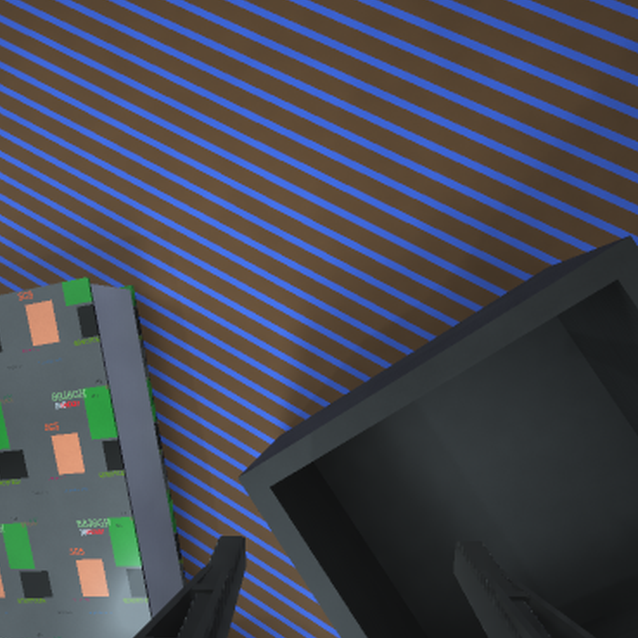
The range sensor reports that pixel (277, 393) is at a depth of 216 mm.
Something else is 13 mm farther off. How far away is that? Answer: 229 mm
